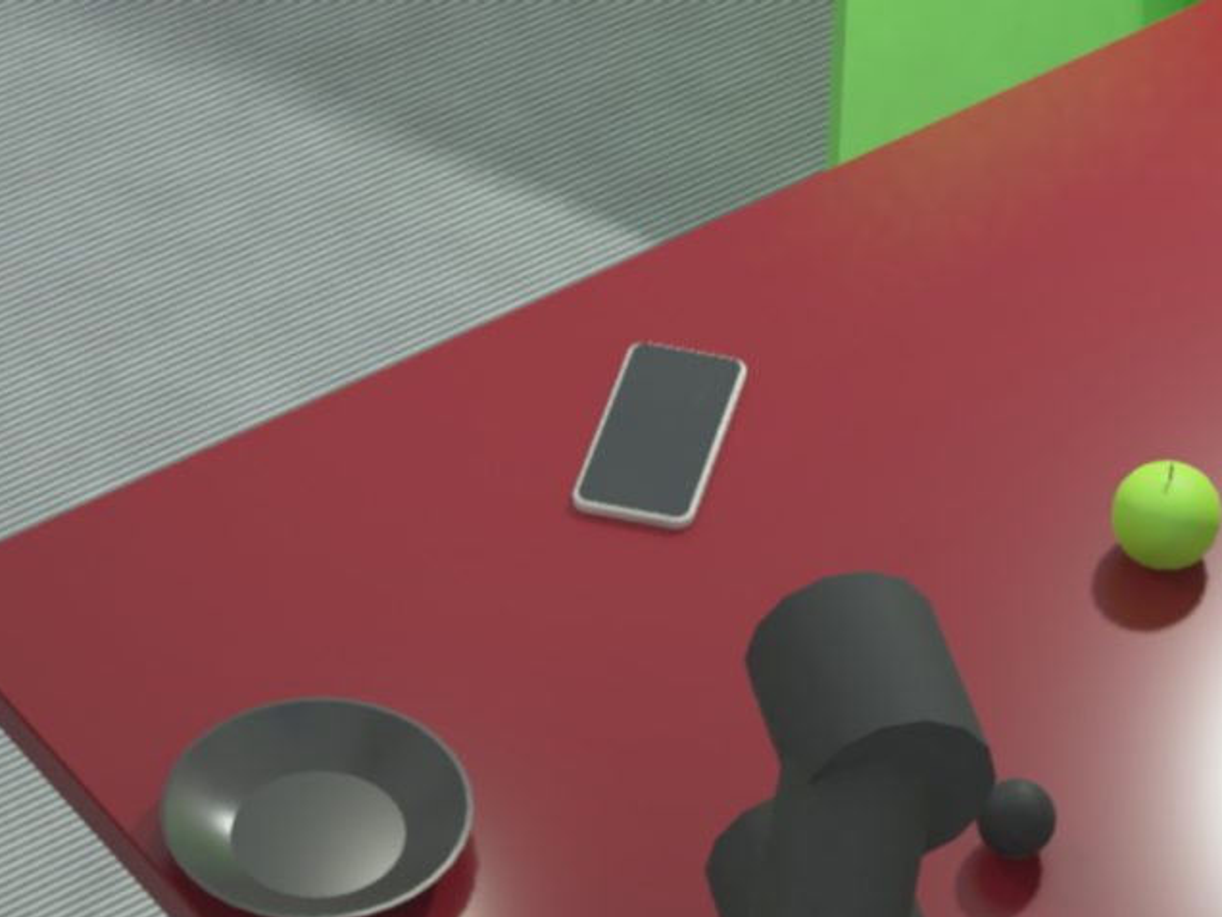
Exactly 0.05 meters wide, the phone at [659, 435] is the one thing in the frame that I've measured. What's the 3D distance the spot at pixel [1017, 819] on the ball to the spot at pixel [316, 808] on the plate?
About 0.27 meters

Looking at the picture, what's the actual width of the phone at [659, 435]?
0.05 meters

